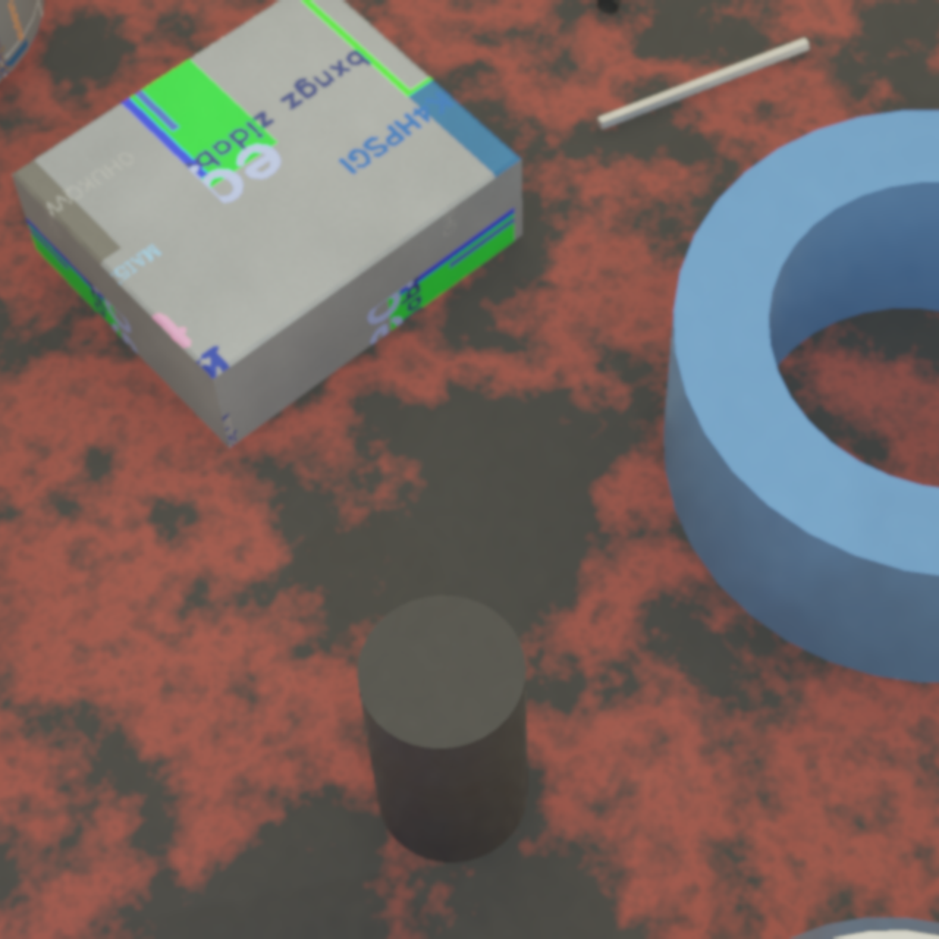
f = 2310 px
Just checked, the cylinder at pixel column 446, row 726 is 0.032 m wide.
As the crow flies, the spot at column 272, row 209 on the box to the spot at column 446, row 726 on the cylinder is 0.157 m.
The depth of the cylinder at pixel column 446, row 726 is 0.45 m.
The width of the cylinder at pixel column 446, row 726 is 0.032 m.
